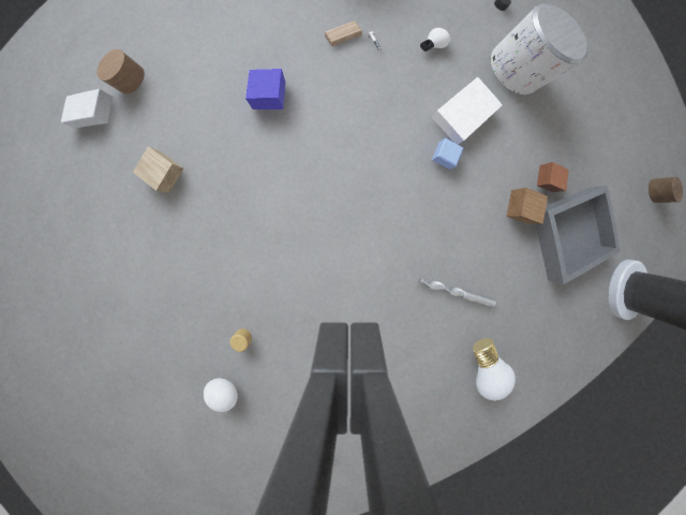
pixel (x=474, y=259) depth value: 34.6cm
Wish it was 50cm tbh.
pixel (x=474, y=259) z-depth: 34.6cm
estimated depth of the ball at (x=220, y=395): 31.3cm
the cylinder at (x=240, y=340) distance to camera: 32.1cm
